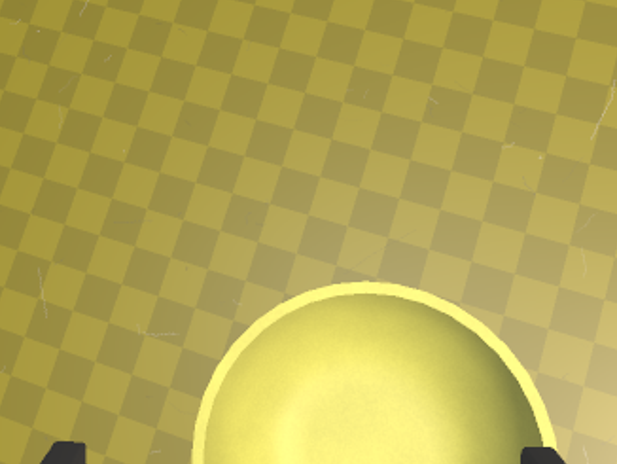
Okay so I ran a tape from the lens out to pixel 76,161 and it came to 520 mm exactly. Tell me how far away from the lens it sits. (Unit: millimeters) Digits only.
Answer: 520
